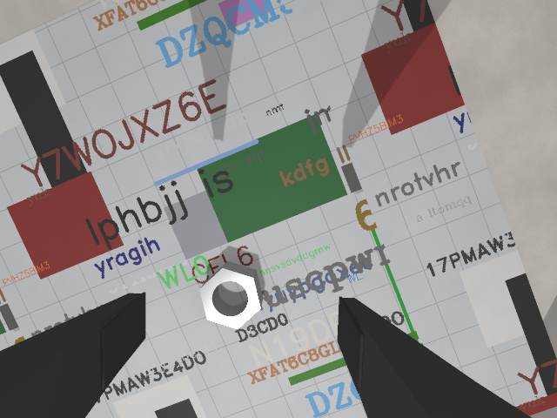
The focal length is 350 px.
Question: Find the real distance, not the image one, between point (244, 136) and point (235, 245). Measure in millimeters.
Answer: 79 mm

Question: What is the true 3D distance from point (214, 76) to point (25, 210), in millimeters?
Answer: 173 mm

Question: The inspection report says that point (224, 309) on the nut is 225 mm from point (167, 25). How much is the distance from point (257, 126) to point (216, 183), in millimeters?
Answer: 55 mm

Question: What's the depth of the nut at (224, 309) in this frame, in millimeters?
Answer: 277 mm

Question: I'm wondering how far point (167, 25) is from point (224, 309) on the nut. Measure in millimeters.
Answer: 225 mm

